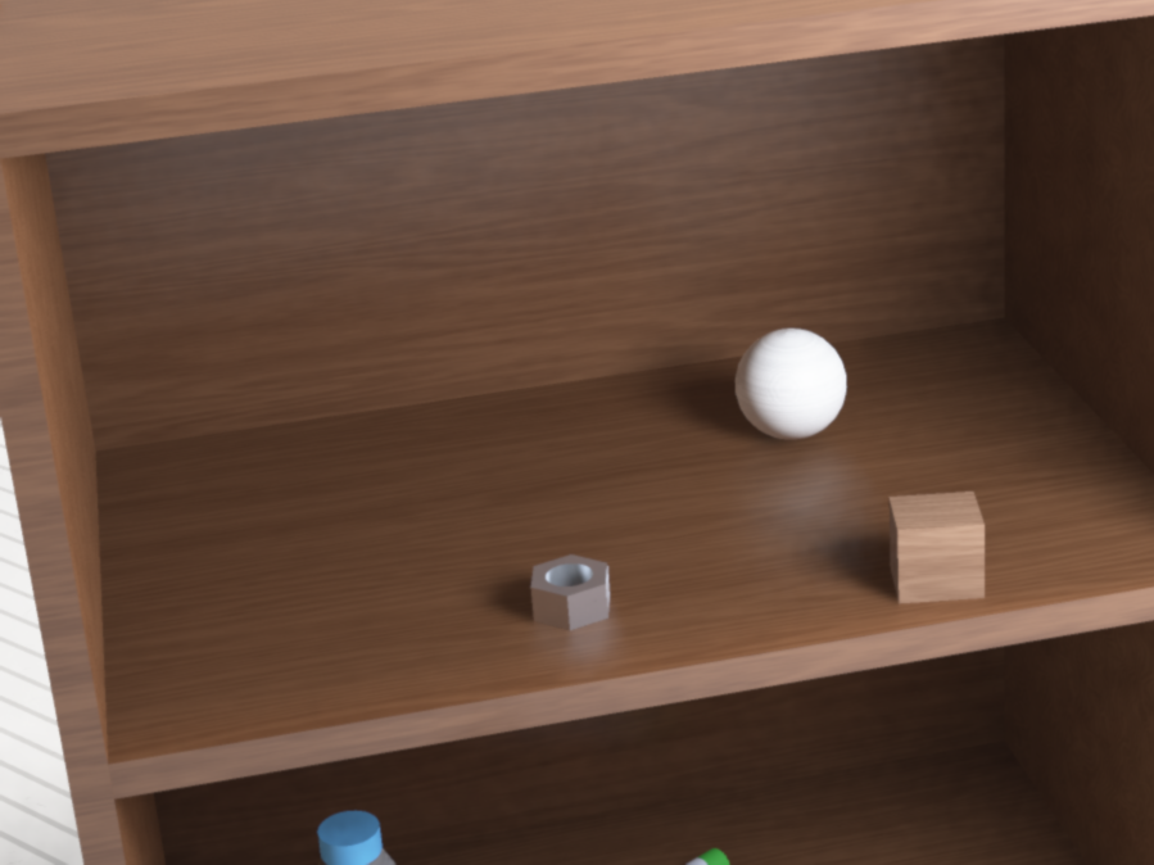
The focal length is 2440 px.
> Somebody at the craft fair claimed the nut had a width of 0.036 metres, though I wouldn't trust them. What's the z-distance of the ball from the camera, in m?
1.165 metres, roughly.
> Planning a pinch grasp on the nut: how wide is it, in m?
Just about 0.033 metres.
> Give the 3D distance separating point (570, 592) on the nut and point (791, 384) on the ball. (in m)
roughly 0.186 metres
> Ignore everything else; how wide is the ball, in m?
Around 0.053 metres across.
